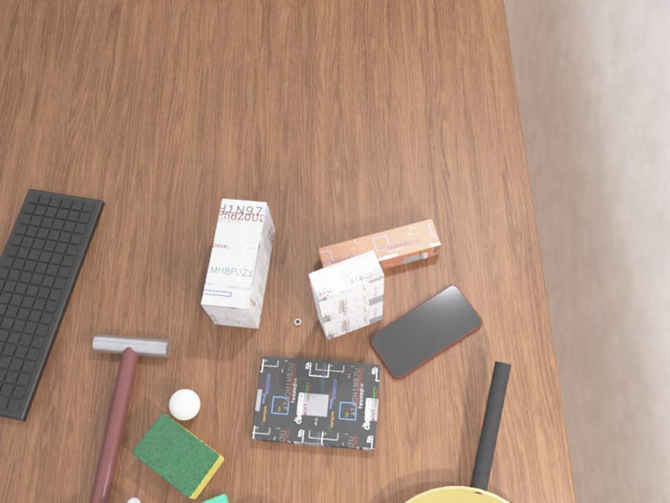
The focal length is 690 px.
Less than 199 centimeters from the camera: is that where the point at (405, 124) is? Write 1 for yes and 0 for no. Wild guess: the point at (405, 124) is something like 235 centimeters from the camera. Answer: 1
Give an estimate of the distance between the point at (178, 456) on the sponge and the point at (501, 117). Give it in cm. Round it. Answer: 74 centimeters
